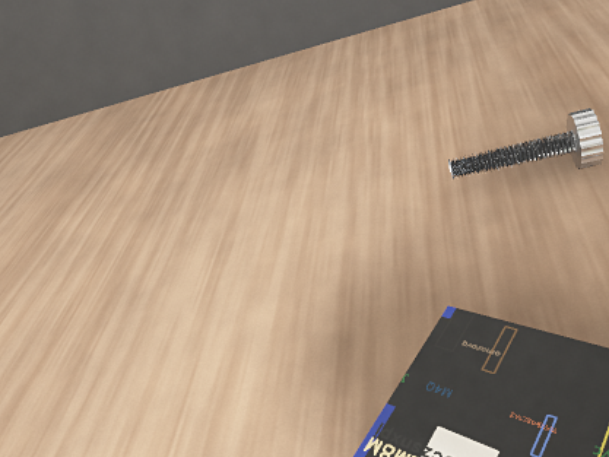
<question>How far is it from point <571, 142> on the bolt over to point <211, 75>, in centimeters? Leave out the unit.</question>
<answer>41.3</answer>
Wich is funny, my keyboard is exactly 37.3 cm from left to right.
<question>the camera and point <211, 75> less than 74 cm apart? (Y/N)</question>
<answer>Y</answer>
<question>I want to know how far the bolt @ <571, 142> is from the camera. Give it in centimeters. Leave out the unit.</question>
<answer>27.5</answer>
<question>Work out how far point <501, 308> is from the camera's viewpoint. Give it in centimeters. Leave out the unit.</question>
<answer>23</answer>
